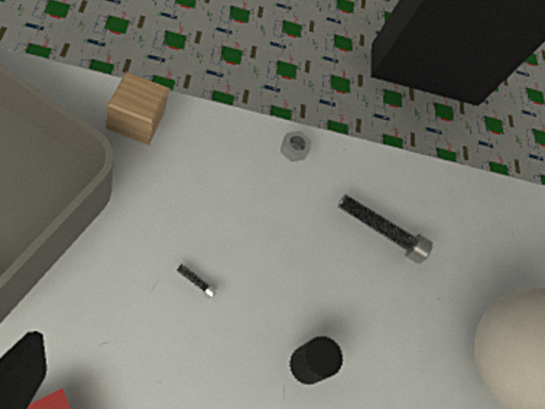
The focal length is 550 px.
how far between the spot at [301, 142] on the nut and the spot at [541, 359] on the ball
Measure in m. 0.168
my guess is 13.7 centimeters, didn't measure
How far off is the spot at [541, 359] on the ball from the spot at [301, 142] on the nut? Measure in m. 0.168
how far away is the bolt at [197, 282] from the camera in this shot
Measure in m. 0.283
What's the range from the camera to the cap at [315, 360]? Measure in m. 0.263
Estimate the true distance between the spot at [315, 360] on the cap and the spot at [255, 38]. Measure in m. 1.442
